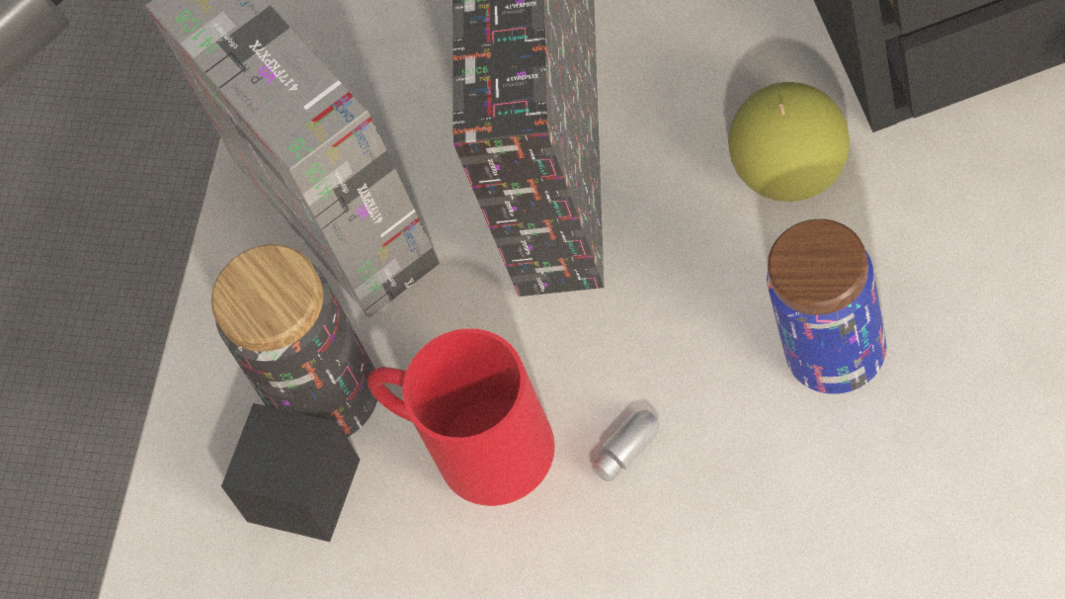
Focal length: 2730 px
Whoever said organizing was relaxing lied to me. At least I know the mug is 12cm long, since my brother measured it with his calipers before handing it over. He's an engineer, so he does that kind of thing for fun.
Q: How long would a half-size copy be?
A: 6cm
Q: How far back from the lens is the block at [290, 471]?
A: Approximately 174cm
